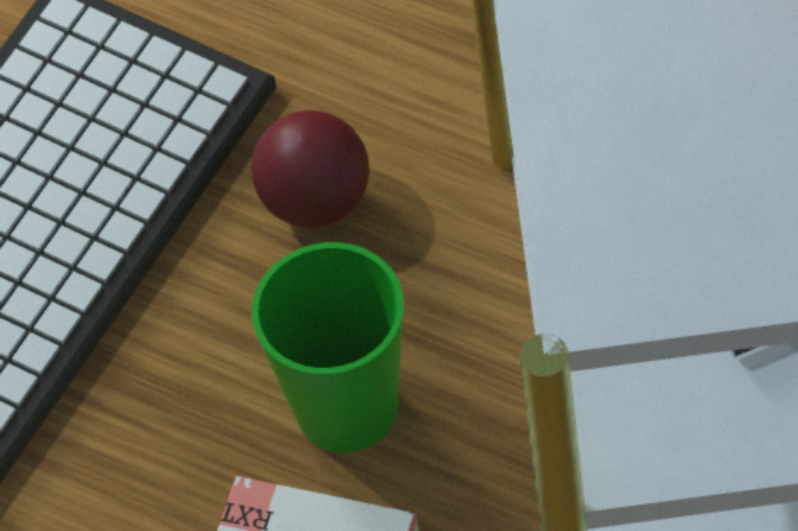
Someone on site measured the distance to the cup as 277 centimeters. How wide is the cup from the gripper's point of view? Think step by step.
Depth = 277.0 cm (your figure)
Opposite edges: (262, 347), (401, 347)
Apparent size = 401 - 262 = 139 px
Focal length ≈ 4530 px
Real size = depth · apparent size / focal length = 277.0 · 139 / 4530 = 8.5 cm
